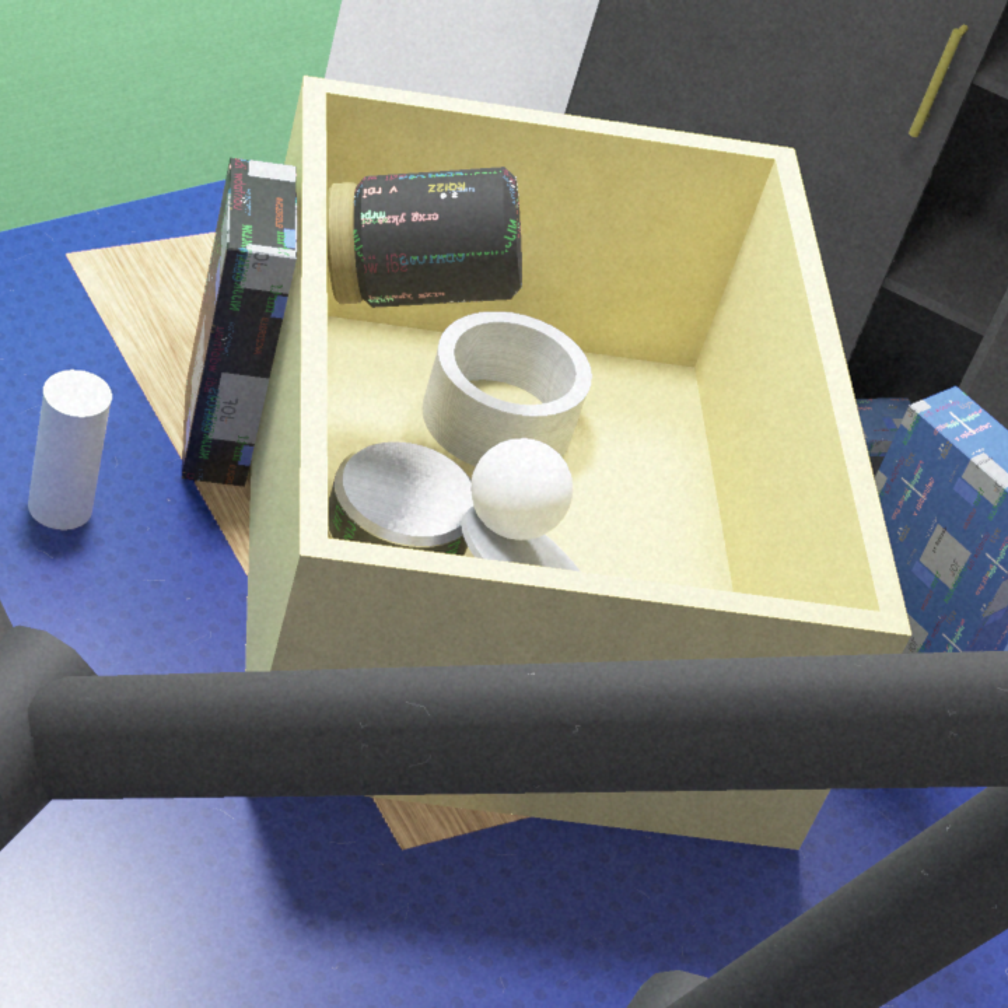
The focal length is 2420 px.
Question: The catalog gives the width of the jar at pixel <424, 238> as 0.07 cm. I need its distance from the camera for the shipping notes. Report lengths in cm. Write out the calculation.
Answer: 0.07 cm can't be right, so I'll go by the picture.
Actual size ≈ 7.2 cm
Endpoints: (420, 173), (427, 304)
Size in pixels = √((427 - 420)² + (304 - 173)²) = 131 px
Depth = focal length · actual size / size in pixels = 2420 · 7.2 / 131 = 133.0 cm
